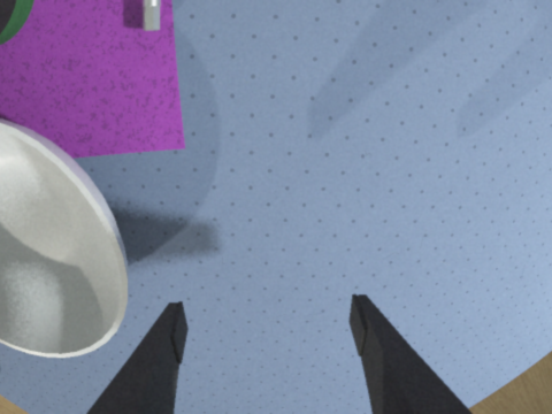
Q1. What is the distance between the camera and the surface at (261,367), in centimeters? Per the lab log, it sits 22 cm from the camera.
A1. It's 22 cm.

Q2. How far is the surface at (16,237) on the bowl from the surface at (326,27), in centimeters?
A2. It comes to 18 cm.

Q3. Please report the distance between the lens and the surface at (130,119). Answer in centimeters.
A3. The depth is 14.7 cm.

